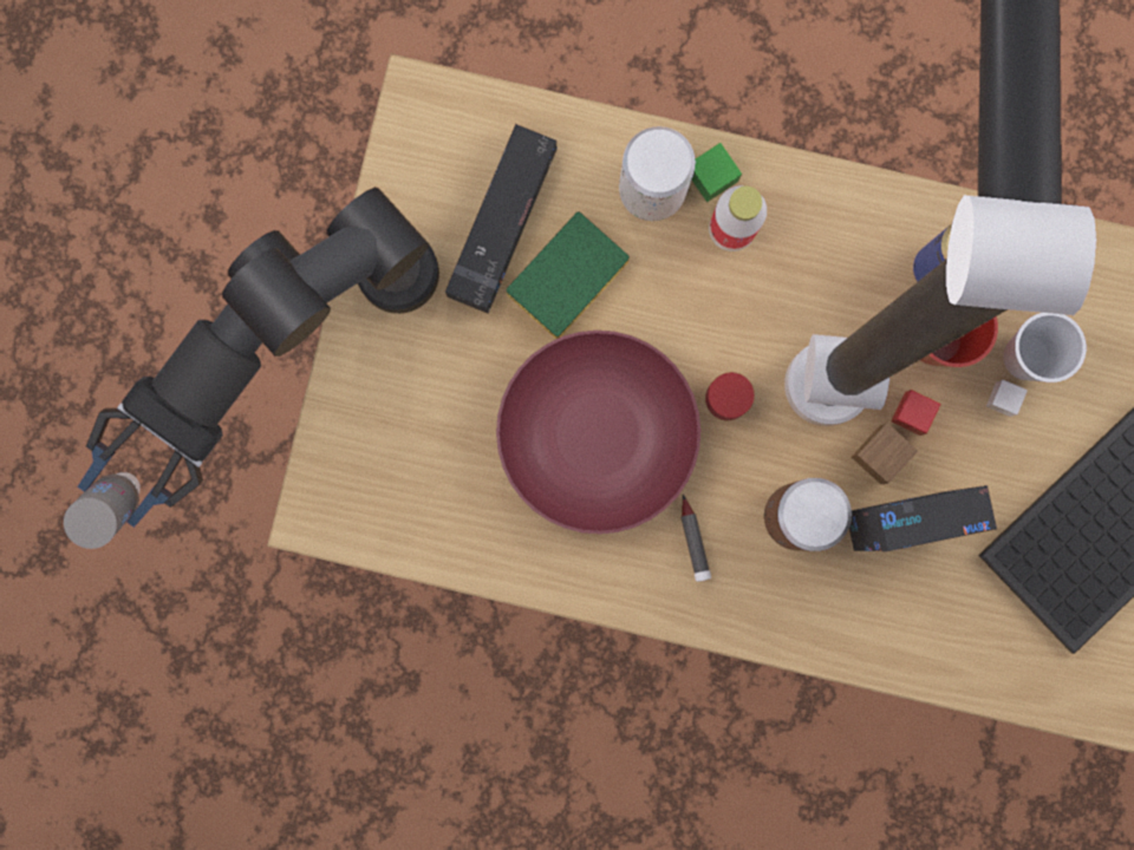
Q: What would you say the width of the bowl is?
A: 0.19 meters
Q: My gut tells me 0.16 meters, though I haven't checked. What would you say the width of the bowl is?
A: 0.19 meters
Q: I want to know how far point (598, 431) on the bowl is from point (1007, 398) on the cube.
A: 0.39 meters
